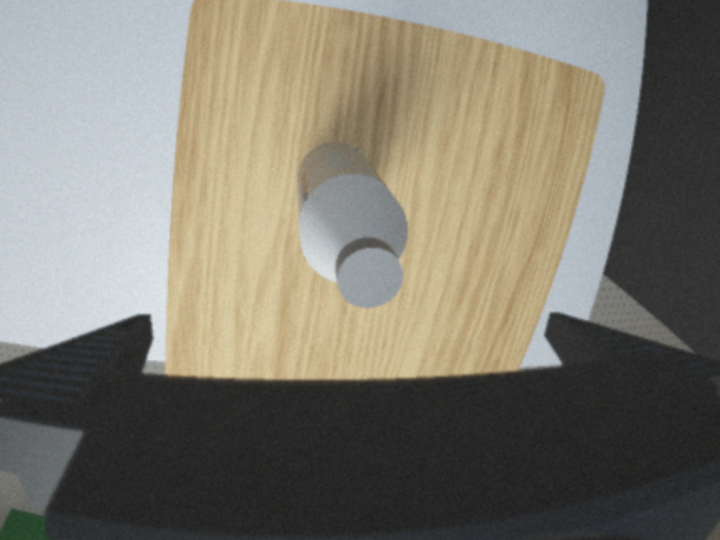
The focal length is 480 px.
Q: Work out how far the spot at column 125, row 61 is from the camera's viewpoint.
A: That's 31.2 centimetres.
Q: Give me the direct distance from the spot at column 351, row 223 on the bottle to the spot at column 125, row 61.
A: It comes to 23.5 centimetres.
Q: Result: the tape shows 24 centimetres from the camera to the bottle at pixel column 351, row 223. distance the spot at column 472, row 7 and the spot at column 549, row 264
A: Straight line: 24.9 centimetres.
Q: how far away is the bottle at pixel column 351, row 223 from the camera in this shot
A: The camera is 24 centimetres from the bottle at pixel column 351, row 223.
